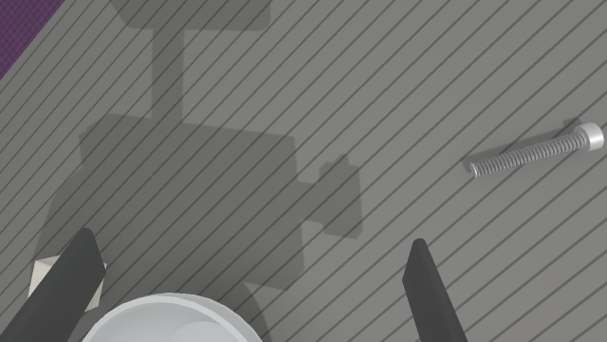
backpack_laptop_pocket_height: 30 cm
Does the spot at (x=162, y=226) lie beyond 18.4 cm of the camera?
Yes.
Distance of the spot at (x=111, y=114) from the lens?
Approx. 23.3 cm.
